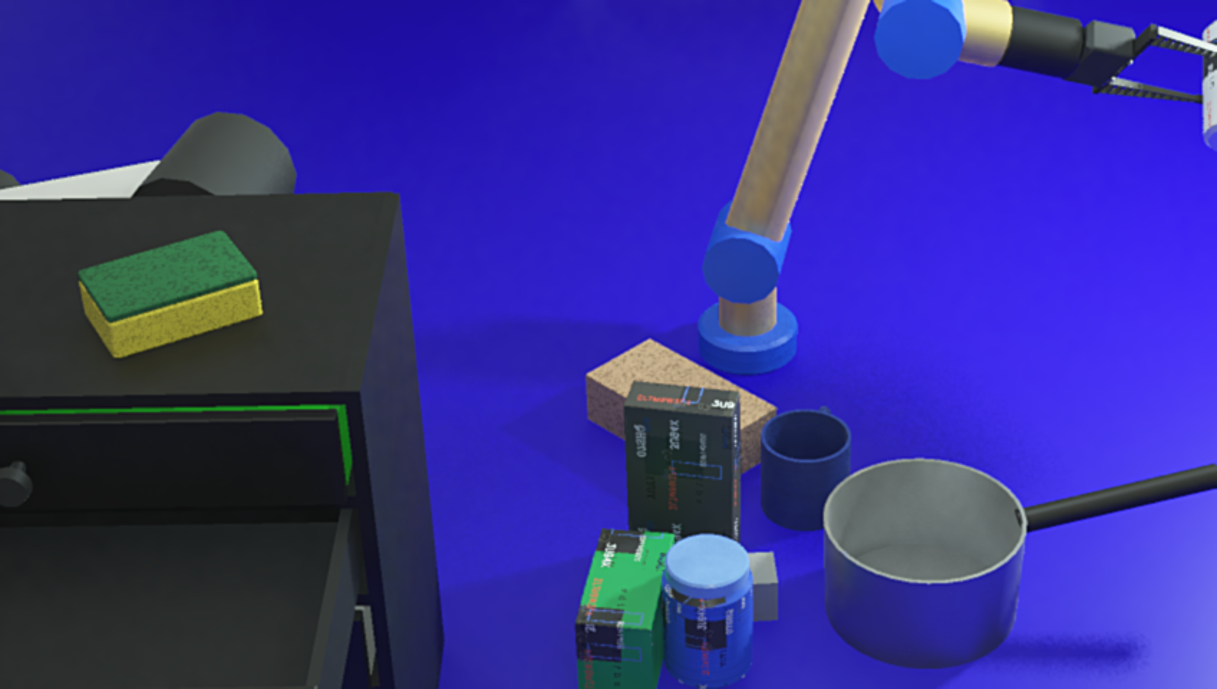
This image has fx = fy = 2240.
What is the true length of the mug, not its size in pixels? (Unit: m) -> The true length of the mug, not its pixel size, is 0.11 meters.
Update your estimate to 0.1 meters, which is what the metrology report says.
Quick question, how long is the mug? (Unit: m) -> The true length of the mug, not its pixel size, is 0.1 meters.
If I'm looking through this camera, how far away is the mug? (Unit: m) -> The mug sits 1.77 meters from the camera.
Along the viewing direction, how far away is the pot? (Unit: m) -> Relative to the camera, the pot sits at a depth of 1.78 meters.
